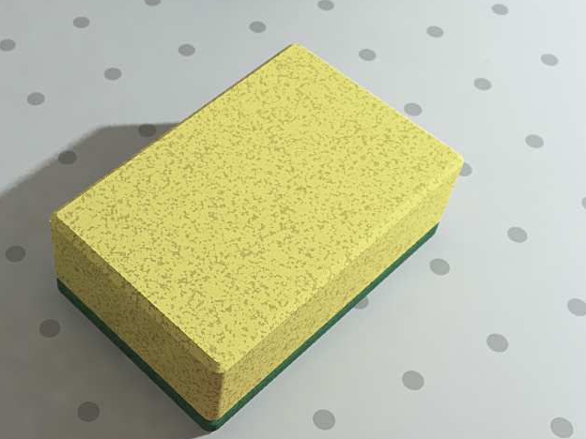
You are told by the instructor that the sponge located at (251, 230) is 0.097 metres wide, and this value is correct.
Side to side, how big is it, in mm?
97 mm
